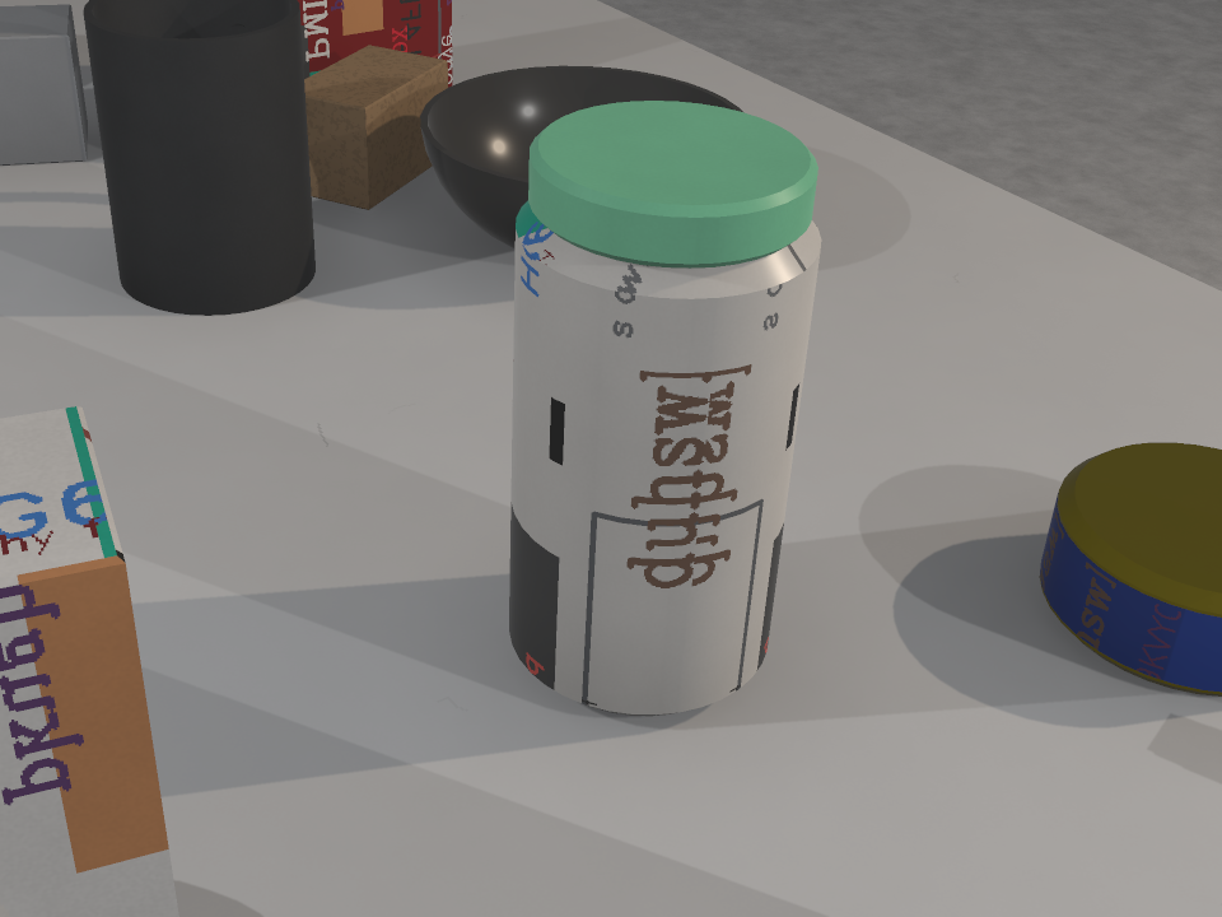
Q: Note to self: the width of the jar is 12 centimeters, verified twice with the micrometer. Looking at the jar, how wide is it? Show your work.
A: True span = 12.0 cm (given)
So the width is 12.0 cm.
